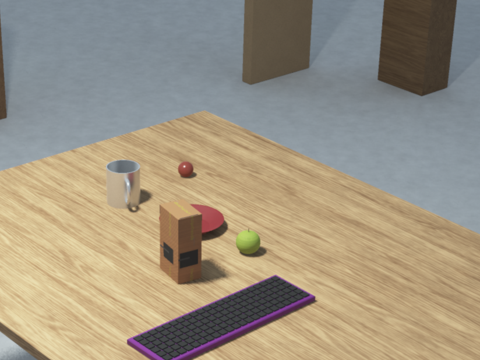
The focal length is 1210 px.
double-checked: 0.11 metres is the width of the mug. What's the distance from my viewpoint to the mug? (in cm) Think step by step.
True size = 11.0 cm (given)
Endpoints: (106, 184), (140, 184)
Apparent size = 140 - 106 = 34 px
Distance from the camera = focal length * true size / apparent size = 1210 * 11.0 / 34 = 391.5 cm
